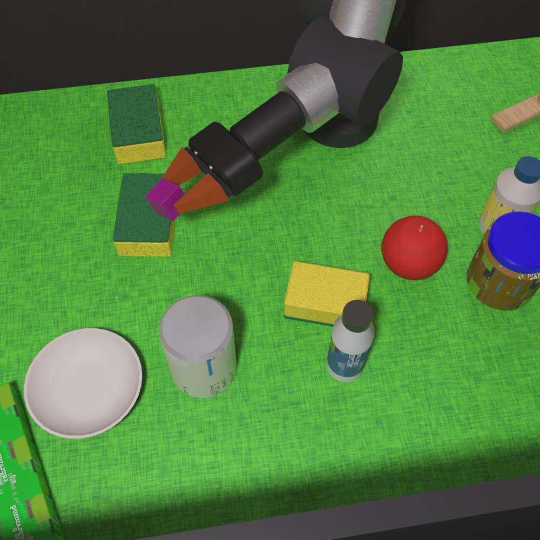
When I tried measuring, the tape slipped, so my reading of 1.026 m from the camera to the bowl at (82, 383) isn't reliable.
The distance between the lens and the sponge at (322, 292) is 0.779 m.
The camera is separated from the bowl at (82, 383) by 0.757 m.
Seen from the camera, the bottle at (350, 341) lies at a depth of 0.681 m.
